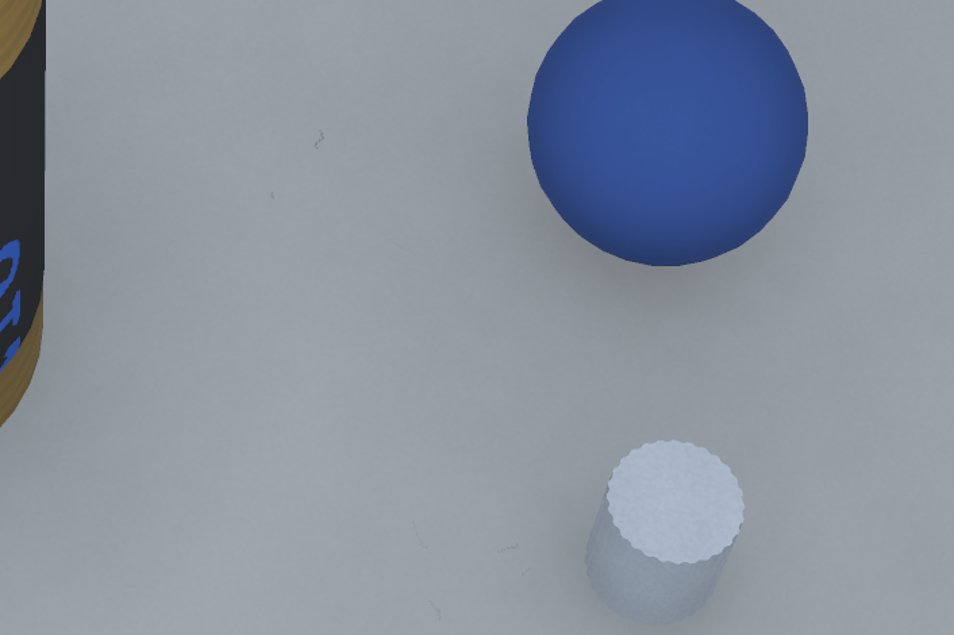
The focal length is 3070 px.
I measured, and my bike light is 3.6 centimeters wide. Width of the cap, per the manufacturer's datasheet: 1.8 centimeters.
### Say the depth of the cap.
The z-distance from the camera to the cap is 39.6 centimeters.

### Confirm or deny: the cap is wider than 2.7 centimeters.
no

